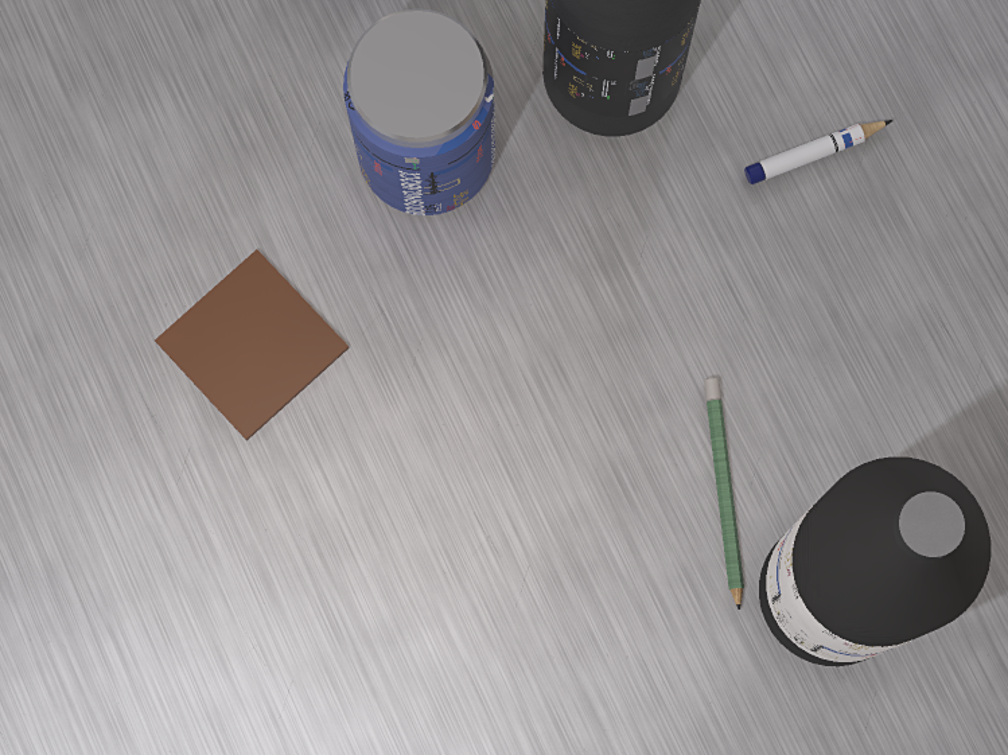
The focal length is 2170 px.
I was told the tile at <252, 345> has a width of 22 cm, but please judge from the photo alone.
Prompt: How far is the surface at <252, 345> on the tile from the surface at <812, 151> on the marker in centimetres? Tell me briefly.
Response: Straight line: 36.5 cm.

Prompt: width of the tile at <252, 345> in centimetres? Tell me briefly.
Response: 8.3 cm

